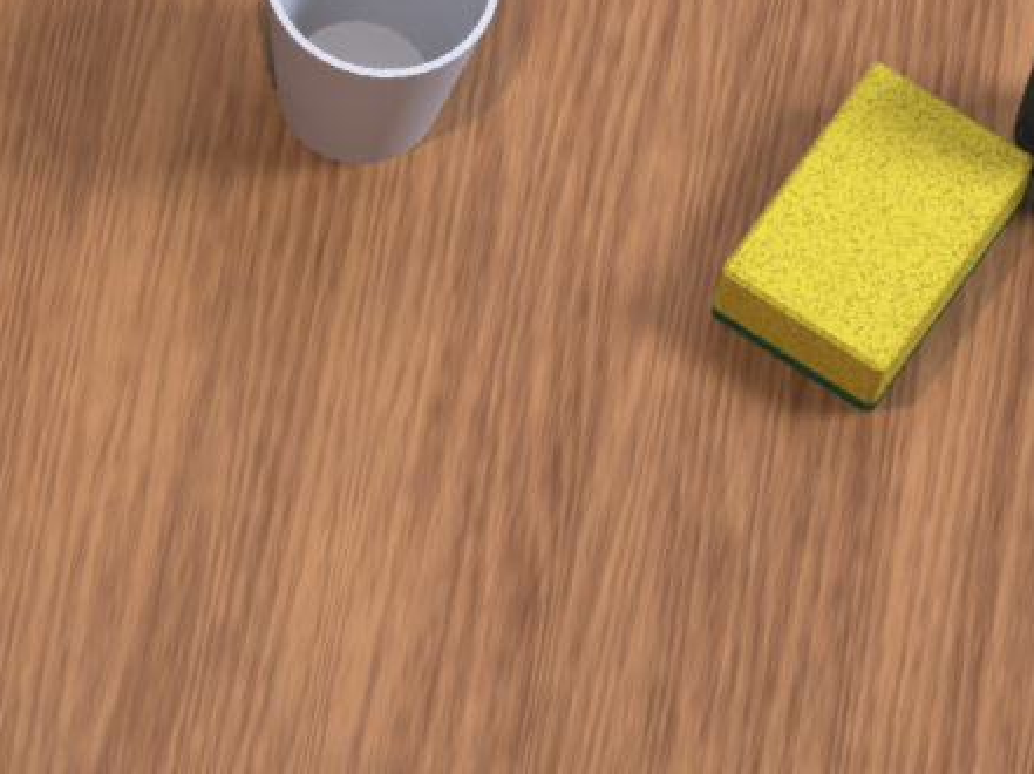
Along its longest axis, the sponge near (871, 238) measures 0.12 m.
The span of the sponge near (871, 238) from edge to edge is 0.08 m.
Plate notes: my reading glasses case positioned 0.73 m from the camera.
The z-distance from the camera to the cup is 4.15 m.
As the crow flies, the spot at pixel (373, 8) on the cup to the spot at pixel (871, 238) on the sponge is 0.21 m.
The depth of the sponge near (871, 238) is 4.1 m.
